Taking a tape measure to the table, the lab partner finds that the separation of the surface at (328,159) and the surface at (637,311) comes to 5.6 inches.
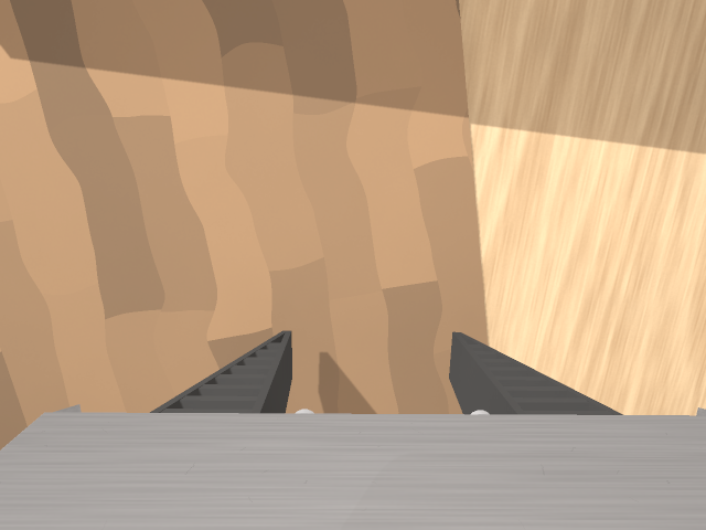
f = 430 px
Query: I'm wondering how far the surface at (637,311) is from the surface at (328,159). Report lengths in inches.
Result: 5.6 inches
